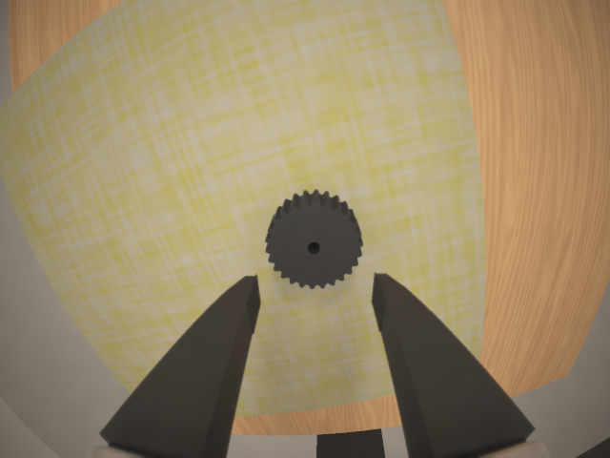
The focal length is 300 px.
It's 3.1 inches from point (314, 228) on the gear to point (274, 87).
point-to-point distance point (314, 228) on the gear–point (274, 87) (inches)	3.1
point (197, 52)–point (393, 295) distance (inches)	6.2
